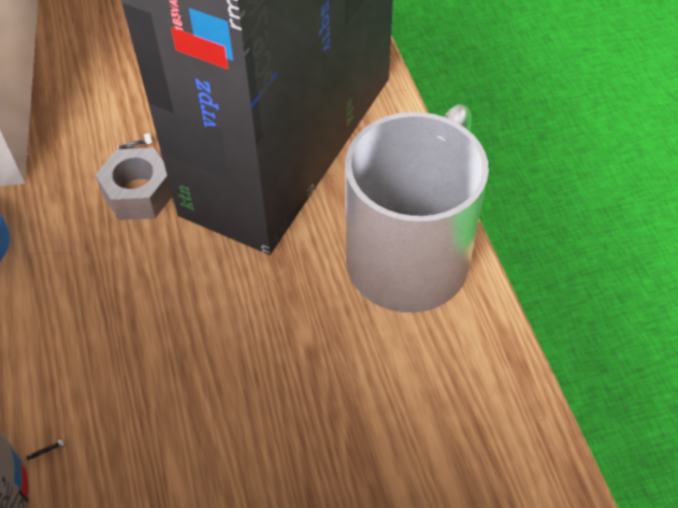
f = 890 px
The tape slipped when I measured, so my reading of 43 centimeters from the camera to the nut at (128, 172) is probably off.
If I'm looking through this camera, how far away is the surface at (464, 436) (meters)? The camera is 0.452 metres from the surface at (464, 436).
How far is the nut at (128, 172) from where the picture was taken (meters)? Somewhere near 0.543 metres.
